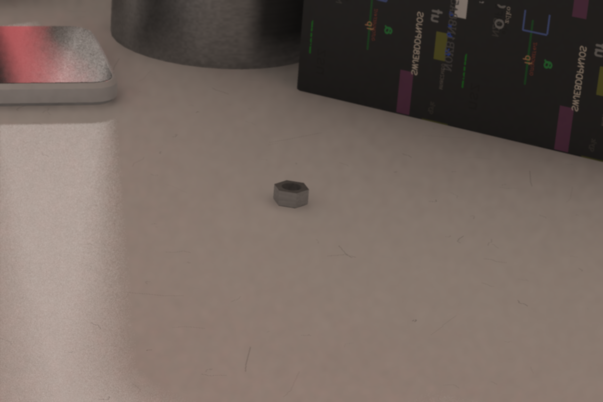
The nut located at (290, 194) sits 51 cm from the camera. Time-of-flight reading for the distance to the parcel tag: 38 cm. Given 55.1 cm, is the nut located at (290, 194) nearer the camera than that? yes
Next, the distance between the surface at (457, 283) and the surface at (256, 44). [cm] 17.4 cm
